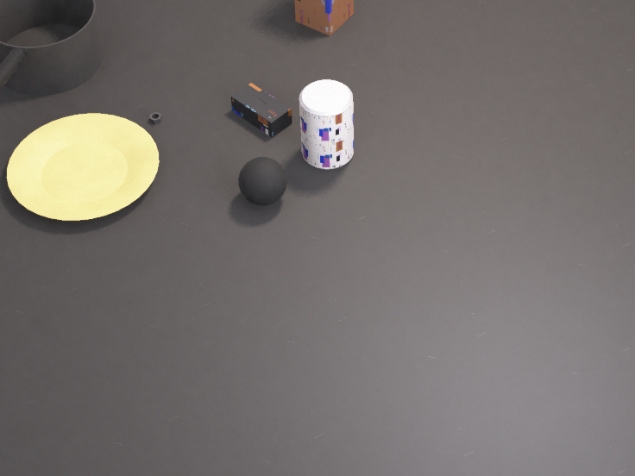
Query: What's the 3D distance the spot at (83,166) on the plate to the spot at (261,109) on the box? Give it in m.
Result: 0.27
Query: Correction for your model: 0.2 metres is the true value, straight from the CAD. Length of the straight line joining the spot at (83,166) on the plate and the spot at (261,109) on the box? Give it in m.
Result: 0.2
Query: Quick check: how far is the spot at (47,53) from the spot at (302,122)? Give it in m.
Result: 0.3
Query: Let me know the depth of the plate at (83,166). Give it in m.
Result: 1.53
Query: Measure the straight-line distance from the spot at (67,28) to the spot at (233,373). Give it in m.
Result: 0.55
